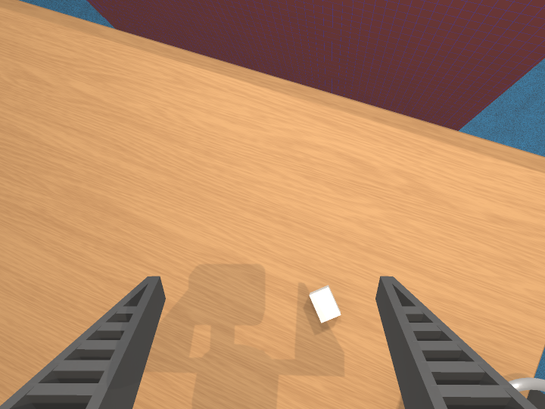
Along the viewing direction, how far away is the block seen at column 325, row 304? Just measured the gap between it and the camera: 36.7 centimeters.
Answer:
36.7 centimeters
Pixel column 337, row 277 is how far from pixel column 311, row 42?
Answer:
About 68.5 centimeters
